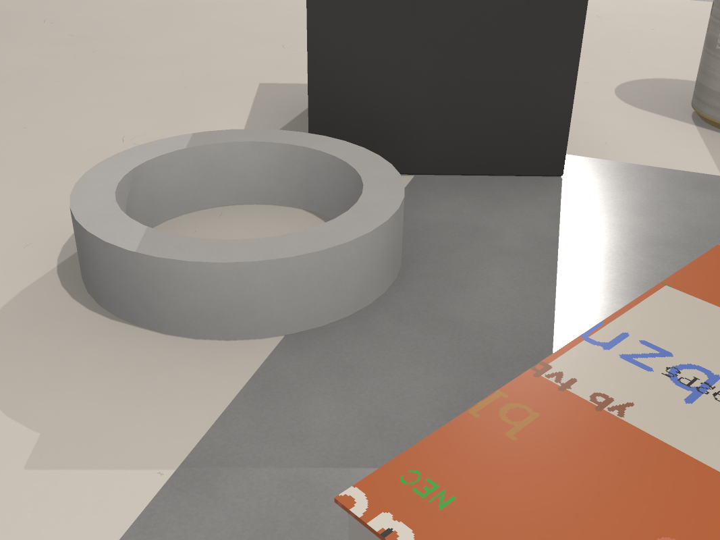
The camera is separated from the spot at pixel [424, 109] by 317 mm.
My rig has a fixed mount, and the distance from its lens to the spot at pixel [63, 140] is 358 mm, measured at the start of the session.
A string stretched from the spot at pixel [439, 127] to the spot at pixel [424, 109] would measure 9 mm.
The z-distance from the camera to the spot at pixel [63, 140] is 358 mm.
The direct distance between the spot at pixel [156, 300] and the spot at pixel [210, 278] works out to 18 mm.
